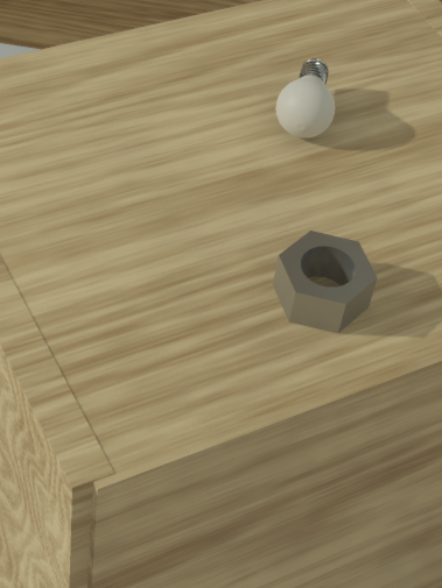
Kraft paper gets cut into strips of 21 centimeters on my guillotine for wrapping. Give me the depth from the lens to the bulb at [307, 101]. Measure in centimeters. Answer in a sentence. I'd say 51.9 cm.
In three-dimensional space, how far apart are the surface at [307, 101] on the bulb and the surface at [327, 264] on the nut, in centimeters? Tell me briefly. Approximately 7.7 cm.
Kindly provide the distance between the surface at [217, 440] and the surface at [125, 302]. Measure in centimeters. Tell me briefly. About 6.8 cm.
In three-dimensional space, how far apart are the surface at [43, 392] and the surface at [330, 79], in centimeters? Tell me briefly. About 21 cm, straight-line.
